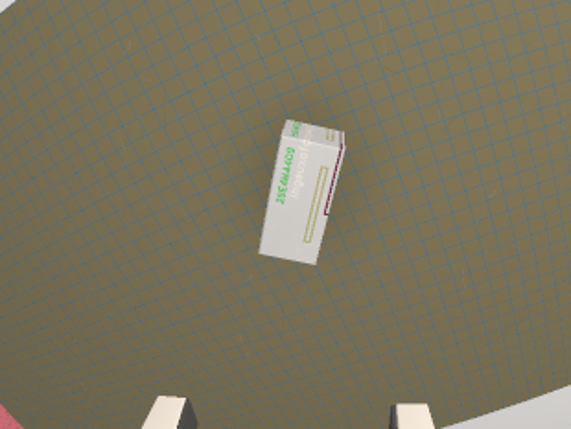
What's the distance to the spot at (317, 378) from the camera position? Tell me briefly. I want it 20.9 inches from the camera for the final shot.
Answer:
Looks like 13.6 inches.
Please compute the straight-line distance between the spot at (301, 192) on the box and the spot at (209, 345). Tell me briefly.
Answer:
Roughly 6.1 inches in a straight line.
